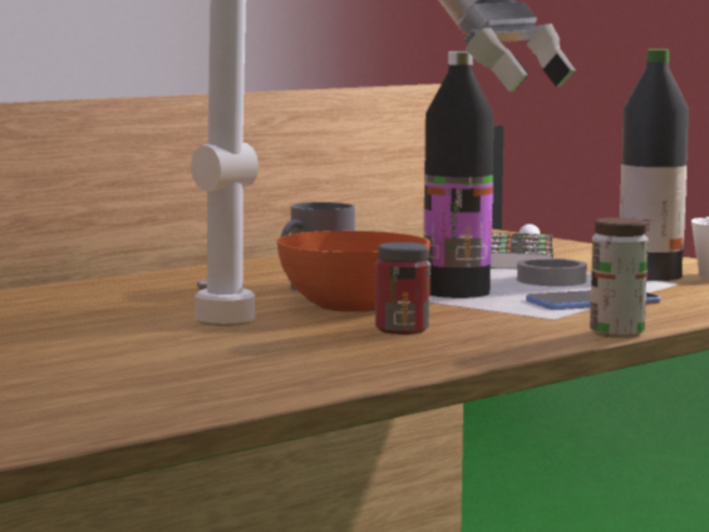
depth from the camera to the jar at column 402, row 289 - 200 centimetres.
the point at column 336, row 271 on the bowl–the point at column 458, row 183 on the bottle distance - 23 centimetres.
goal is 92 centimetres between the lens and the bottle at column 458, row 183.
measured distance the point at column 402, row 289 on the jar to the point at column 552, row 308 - 26 centimetres.
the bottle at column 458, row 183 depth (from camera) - 223 centimetres.
